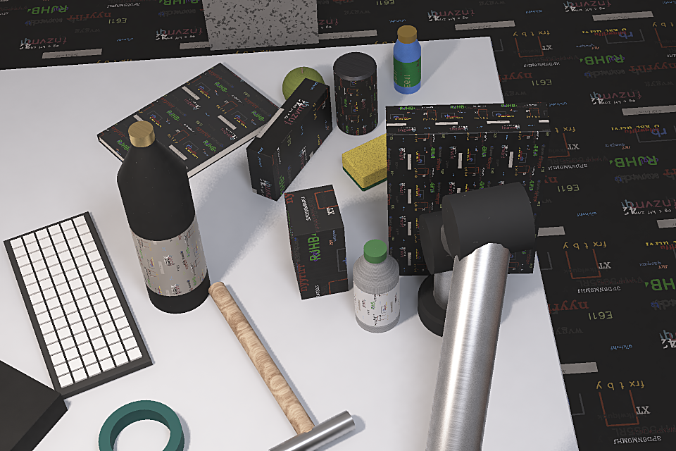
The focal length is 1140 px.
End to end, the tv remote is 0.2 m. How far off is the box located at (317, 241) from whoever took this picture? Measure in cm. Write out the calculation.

Physical span ≈ 15.4 cm
Edges: (311, 188), (324, 294)
Apparent span = sqrt((324 - 311)^2 + (294 - 188)^2) = 107 px
Depth = focal length * physical span / apparent span = 1140 * 15.4 / 107 = 164.1 cm
